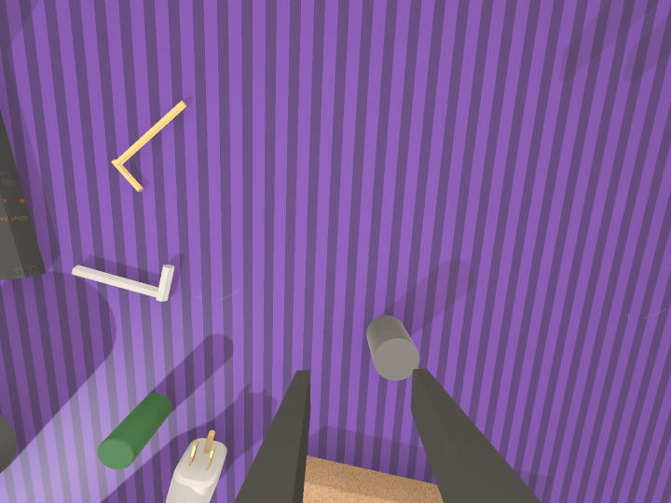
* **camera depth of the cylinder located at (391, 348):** 6.9 inches.
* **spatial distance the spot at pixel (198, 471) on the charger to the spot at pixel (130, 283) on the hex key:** 5.6 inches.
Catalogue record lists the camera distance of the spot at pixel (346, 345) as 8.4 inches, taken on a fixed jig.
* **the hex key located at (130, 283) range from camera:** 7.7 inches.
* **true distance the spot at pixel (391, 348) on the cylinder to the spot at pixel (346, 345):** 1.9 inches.
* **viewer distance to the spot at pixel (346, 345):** 8.4 inches.
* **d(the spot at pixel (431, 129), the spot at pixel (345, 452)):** 10.3 inches.
